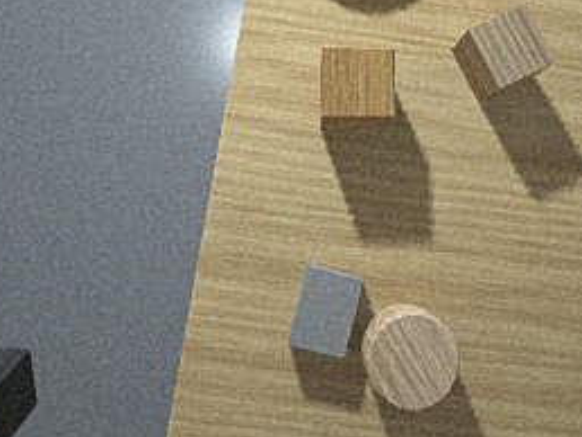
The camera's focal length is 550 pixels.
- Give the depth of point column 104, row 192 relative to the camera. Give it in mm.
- 956 mm
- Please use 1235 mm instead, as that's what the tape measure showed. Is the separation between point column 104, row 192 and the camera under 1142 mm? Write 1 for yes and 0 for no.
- 0
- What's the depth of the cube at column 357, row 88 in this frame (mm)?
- 348 mm
